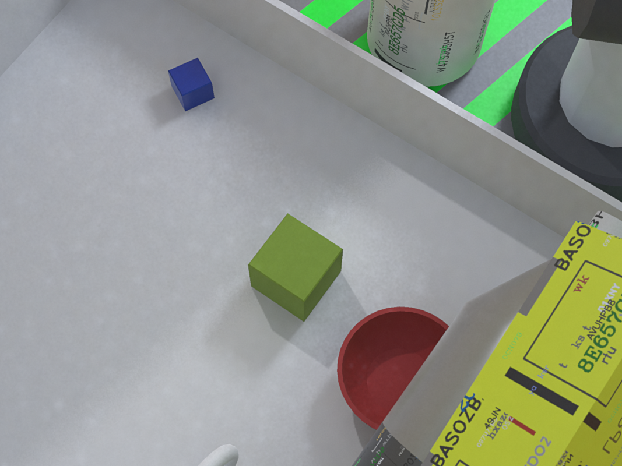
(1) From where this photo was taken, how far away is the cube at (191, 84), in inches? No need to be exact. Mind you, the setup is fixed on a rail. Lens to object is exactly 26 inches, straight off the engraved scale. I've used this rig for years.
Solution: 26 inches
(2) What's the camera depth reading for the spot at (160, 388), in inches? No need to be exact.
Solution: 24 inches
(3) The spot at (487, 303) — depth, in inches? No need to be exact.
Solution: 19 inches
